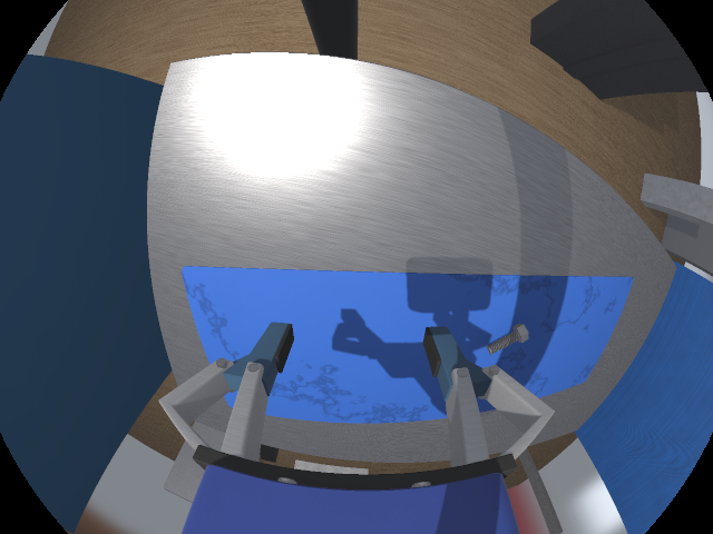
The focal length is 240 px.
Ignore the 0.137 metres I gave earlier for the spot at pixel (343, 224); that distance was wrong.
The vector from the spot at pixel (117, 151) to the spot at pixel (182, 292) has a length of 0.216 metres.
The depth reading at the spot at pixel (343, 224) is 0.19 metres.
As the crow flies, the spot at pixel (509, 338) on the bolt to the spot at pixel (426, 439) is 0.222 metres.
